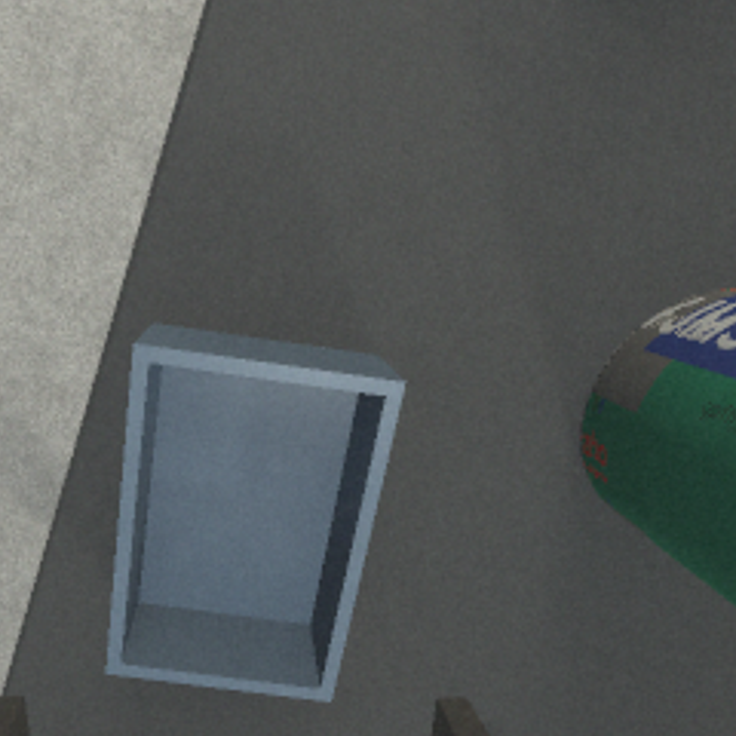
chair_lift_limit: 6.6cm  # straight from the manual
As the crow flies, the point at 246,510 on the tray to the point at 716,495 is 12cm.
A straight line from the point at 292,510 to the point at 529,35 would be 13.9cm long.
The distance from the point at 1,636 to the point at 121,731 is 101.5cm.
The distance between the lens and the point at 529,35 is 19.8cm.
